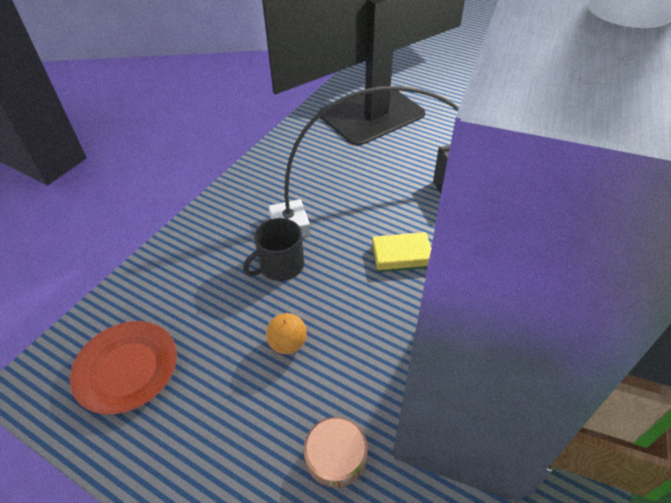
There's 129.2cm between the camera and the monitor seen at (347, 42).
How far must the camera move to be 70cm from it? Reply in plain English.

That would be 59.2cm.

